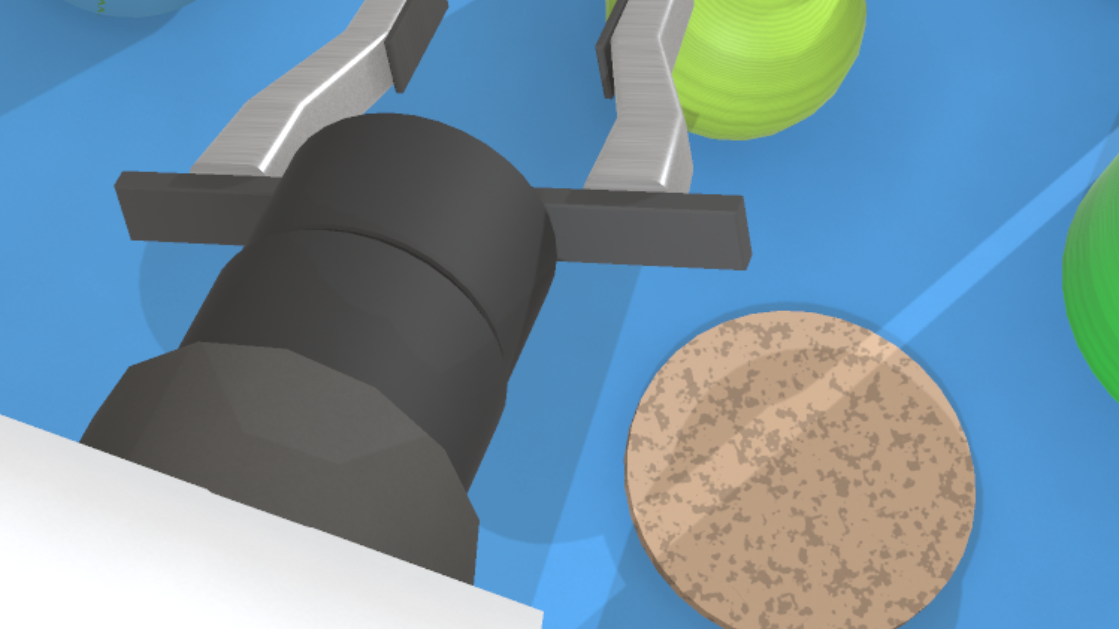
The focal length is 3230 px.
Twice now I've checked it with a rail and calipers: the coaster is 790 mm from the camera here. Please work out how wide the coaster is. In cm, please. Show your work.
Distance ≈ 79.0 cm, as given
Edges: (674, 355), (924, 605)
Size in pixels = √((924 - 674)² + (605 - 355)²) = 354 px
True size = distance · size in pixels / focal length = 79.0 · 354 / 3230 = 8.7 cm
